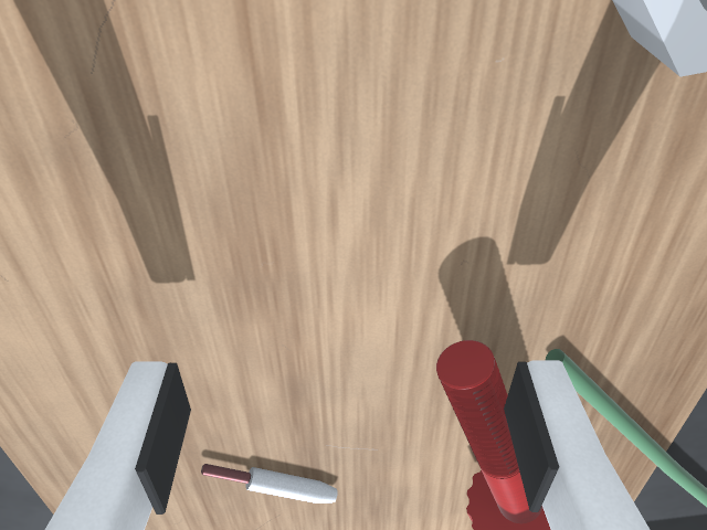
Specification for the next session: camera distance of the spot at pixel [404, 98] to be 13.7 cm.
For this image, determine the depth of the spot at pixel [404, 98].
Roughly 11.9 cm.
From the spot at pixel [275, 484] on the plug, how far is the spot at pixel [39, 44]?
Roughly 16.2 cm.
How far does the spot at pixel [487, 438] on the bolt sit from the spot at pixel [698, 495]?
Roughly 13.3 cm.
